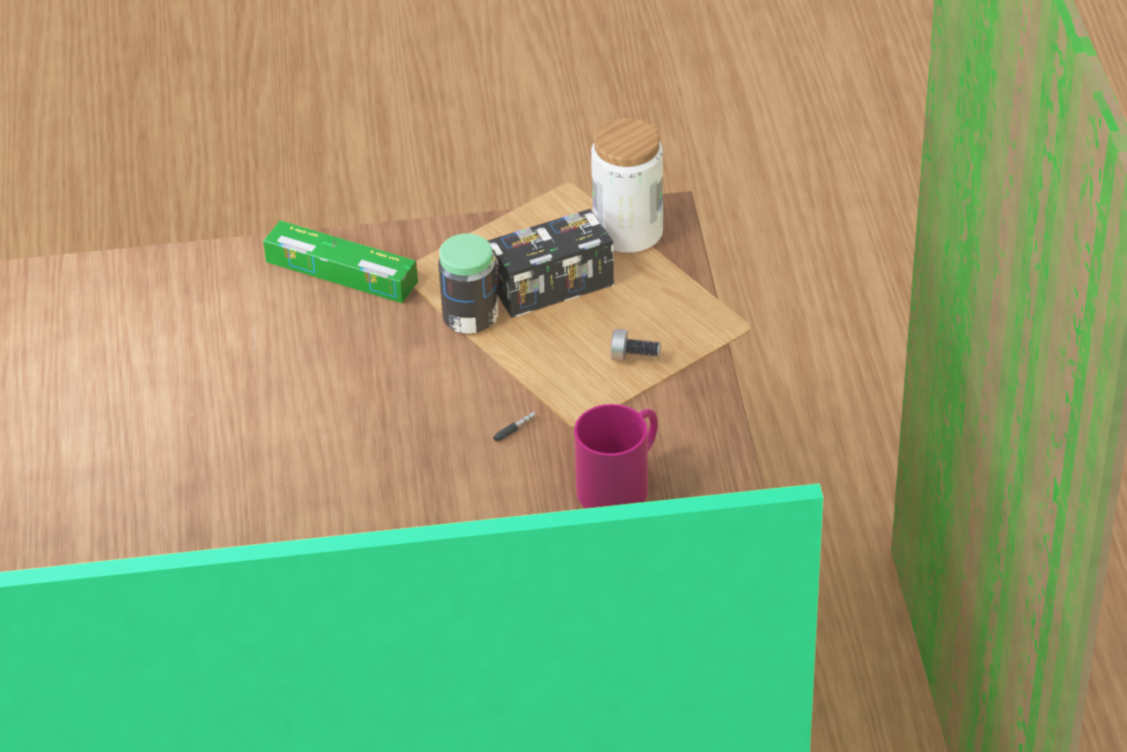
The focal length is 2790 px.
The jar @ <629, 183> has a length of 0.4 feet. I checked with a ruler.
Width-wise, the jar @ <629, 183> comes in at 0.2 feet.
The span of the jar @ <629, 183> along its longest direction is 0.4 feet.
